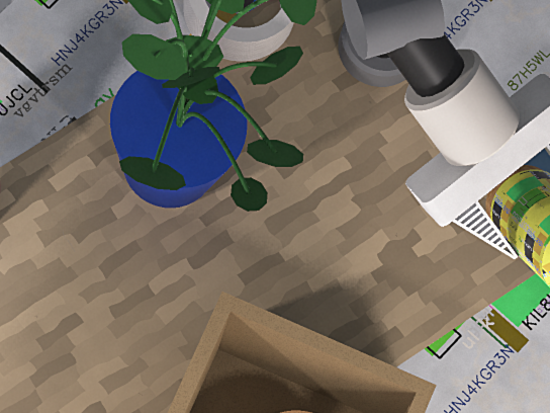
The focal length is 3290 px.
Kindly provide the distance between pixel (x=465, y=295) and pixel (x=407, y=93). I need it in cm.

42

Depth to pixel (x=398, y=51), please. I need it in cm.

254

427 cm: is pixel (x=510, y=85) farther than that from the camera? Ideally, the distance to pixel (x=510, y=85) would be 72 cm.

no

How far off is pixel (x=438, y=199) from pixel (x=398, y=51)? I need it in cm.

13

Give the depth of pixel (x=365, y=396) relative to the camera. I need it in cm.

287

